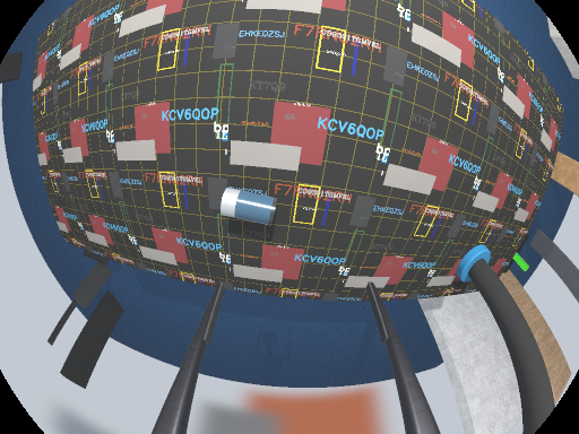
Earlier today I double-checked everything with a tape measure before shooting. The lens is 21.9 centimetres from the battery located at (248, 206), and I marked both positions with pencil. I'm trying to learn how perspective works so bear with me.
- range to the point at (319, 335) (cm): 181
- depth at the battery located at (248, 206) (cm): 21.9
